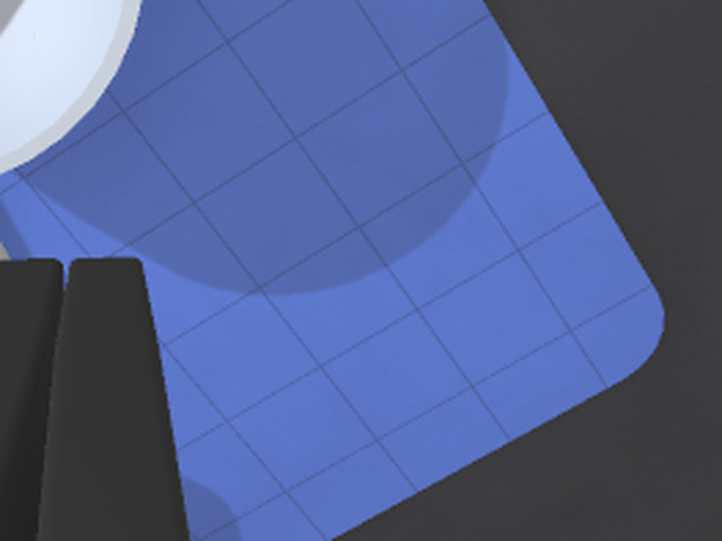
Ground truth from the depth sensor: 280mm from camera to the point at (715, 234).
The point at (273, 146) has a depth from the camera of 246mm.
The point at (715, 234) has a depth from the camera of 280mm.
